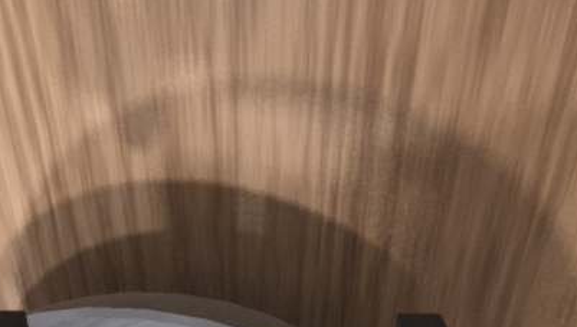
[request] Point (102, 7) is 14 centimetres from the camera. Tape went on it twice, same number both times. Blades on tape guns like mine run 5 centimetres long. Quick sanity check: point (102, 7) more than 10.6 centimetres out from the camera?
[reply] yep
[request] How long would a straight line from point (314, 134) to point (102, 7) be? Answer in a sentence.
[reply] It comes to 5.6 centimetres.
